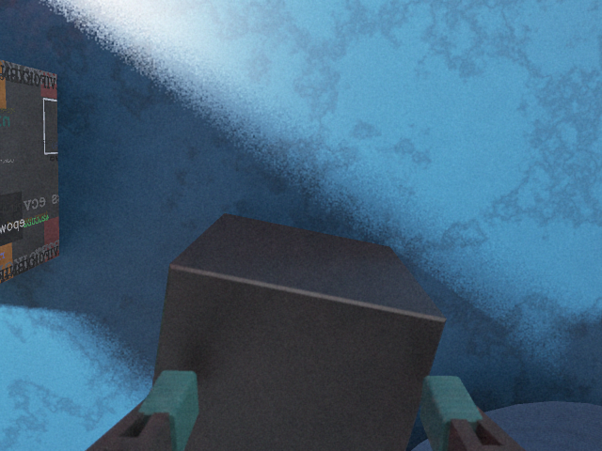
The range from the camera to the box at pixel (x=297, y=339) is 11 centimeters.
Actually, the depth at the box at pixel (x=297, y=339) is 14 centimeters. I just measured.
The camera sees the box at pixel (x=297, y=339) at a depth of 14 centimeters.
